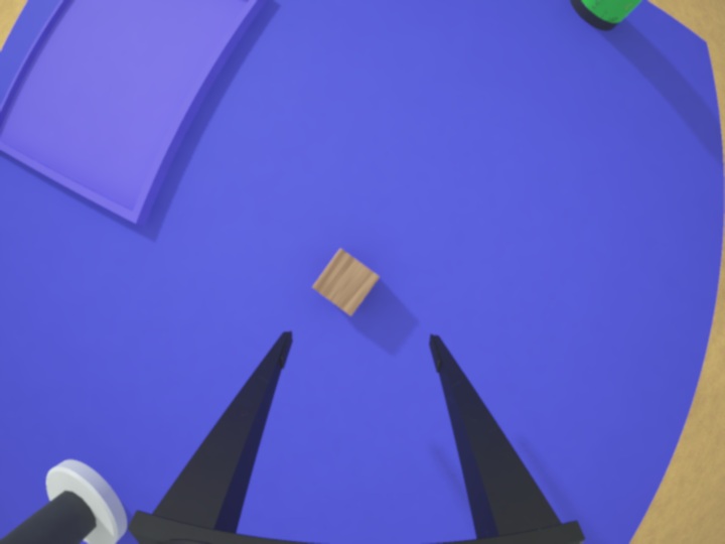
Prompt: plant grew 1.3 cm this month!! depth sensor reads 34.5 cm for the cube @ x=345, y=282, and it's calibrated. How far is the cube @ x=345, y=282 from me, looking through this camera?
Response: 34.5 cm

